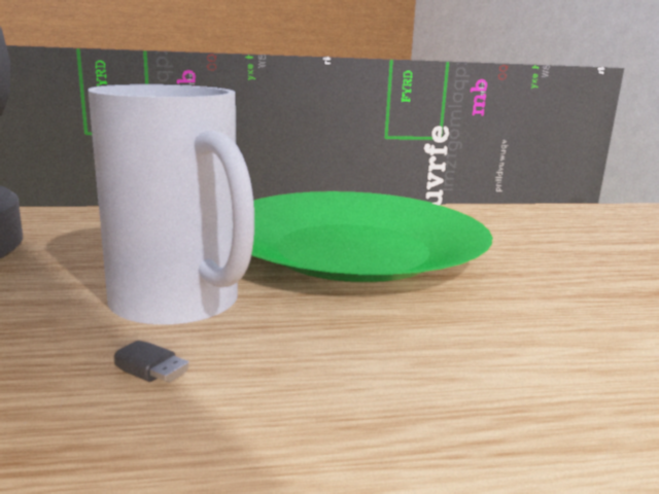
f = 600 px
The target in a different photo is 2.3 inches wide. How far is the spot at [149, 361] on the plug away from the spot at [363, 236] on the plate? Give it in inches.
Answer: 8.8
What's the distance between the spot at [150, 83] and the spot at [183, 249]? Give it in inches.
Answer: 17.6
